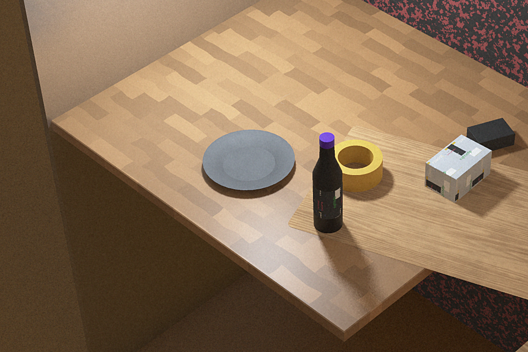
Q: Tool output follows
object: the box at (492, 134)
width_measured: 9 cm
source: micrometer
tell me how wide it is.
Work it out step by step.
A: Actual span = 9.0 cm (your figure)
There's nothing to calculate: the width is 9.0 cm.
